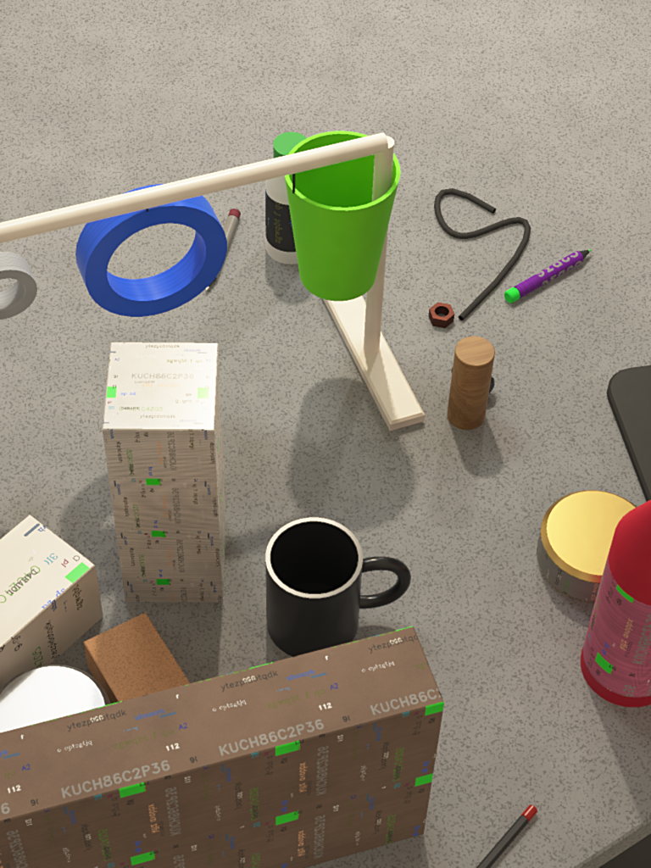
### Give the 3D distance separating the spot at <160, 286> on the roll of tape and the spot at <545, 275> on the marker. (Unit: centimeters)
36.7 cm

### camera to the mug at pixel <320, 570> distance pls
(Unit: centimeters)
122.4 cm

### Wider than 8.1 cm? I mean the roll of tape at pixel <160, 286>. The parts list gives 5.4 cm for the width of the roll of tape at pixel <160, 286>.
no

